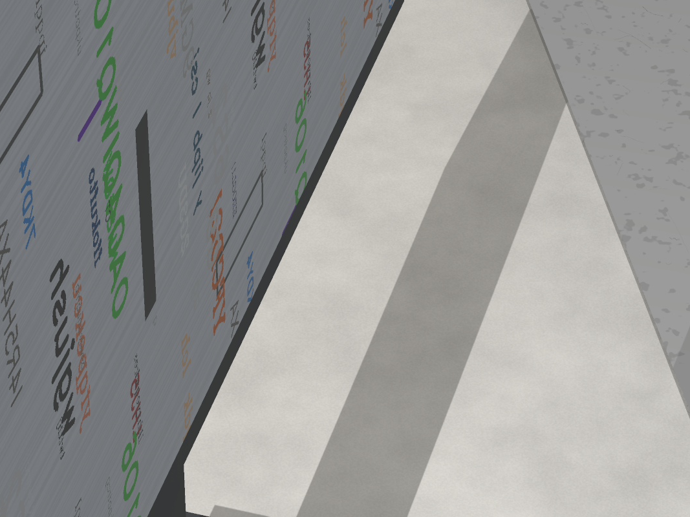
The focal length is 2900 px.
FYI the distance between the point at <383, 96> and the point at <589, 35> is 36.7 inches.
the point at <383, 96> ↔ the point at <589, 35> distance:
36.7 inches.
